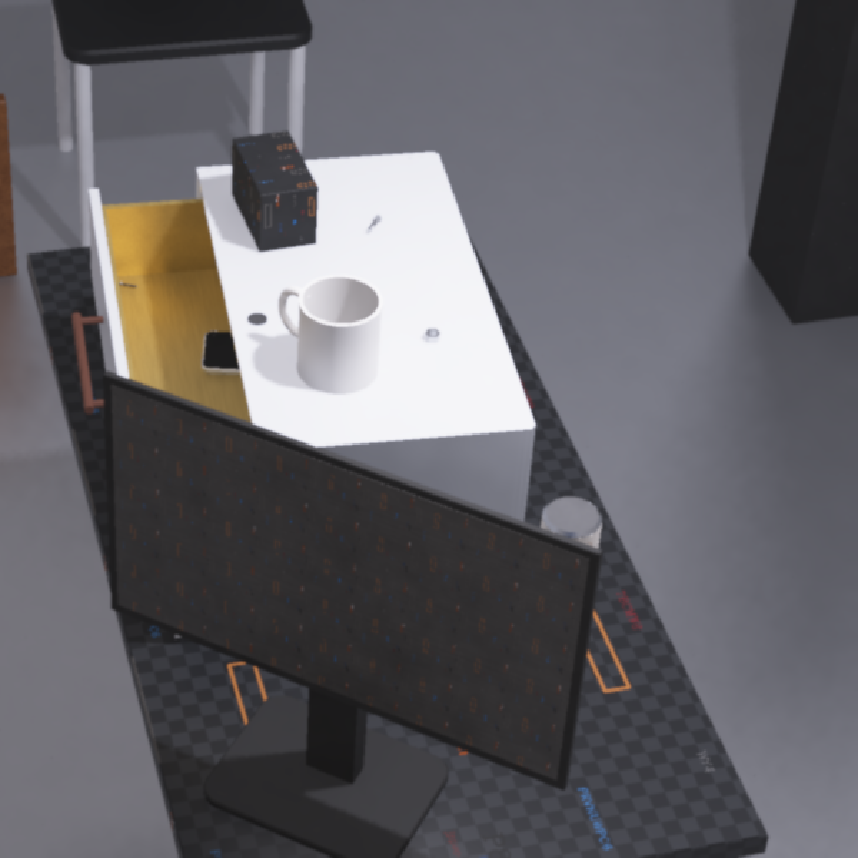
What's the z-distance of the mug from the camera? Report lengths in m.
~2.46 m
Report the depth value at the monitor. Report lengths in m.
~2.3 m
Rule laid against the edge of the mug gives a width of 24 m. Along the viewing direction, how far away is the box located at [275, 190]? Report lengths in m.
~2.66 m
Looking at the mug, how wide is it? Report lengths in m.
I think there's been a mix-up: it looks like 0.09 m, not 24 m.
